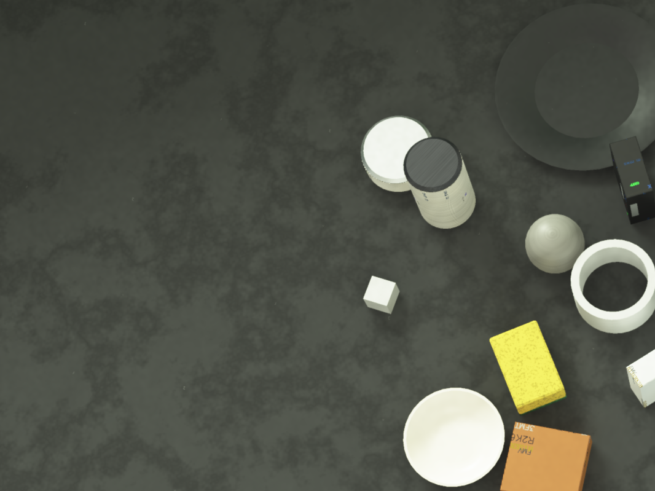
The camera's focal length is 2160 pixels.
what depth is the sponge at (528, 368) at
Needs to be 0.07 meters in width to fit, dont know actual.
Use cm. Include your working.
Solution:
Real size ≈ 5.5 cm
Endpoints: (504, 377), (551, 358)
Apparent size = √((551 − 504)² + (377 − 358)²) = 51 px
Depth = focal length × real size / apparent size = 2160 × 5.5 / 51 = 232.9 cm
